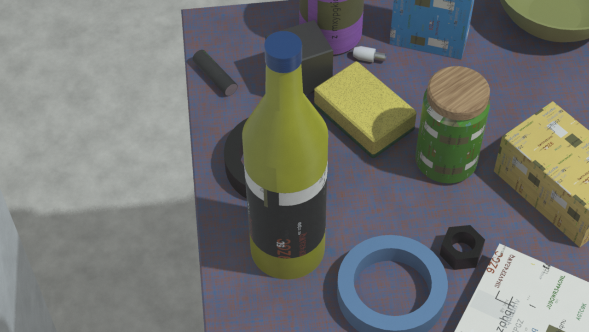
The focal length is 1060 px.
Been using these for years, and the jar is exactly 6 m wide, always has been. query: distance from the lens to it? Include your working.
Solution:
6 m can't be right, so I'll go by the picture.
True size ≈ 6.5 cm
Opposite edges: (420, 118), (484, 131)
Size in pixels = √((484 - 420)² + (131 - 118)²) = 65 px
Depth = focal length · true size / size in pixels = 1060 · 6.5 / 65 = 106.0 cm
